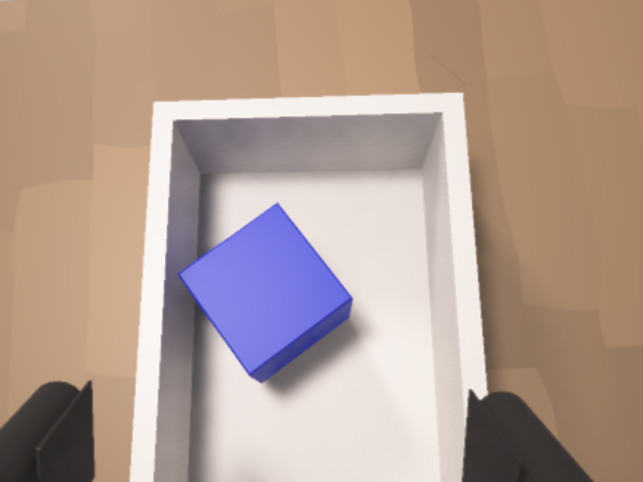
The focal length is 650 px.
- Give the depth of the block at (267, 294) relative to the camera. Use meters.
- Approximately 0.205 metres.
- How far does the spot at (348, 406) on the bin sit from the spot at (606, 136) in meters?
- Approximately 0.148 metres.
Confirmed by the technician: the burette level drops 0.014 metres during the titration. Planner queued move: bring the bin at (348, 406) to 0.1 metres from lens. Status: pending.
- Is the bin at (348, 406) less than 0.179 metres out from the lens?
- No.
